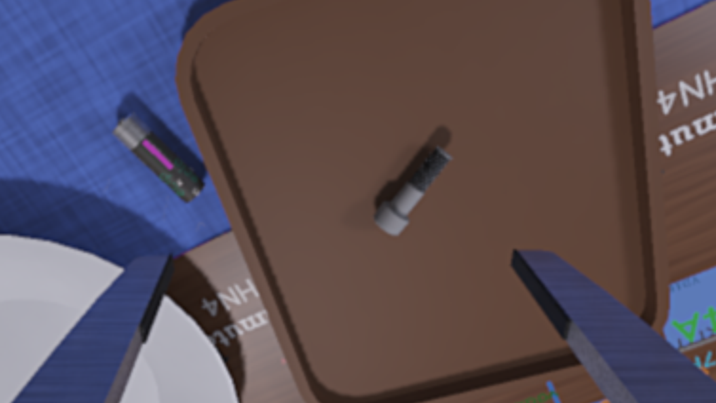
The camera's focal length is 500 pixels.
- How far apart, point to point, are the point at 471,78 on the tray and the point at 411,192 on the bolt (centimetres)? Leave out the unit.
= 6
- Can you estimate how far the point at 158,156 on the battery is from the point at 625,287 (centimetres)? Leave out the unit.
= 25.9
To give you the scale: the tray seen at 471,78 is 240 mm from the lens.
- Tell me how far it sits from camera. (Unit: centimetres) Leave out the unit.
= 24
